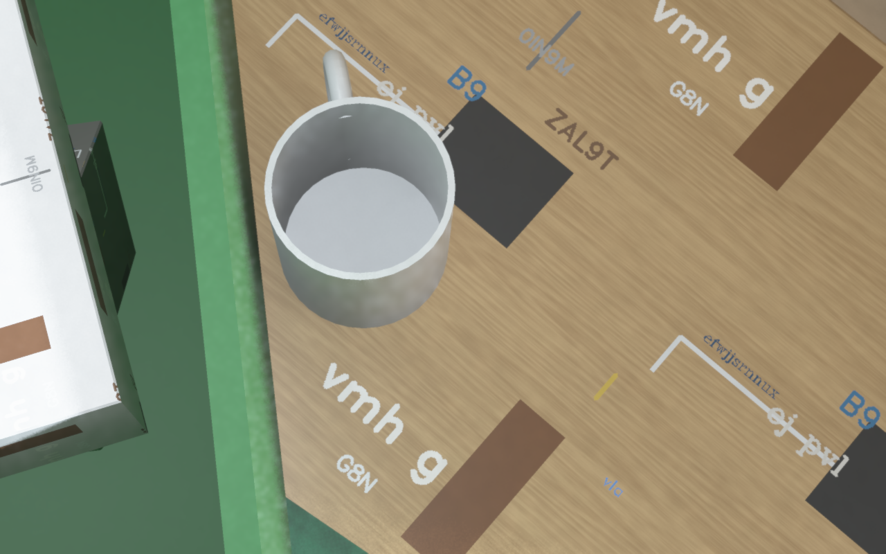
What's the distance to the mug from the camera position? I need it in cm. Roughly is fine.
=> around 85 cm
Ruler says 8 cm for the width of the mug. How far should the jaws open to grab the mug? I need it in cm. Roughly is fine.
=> 8 cm
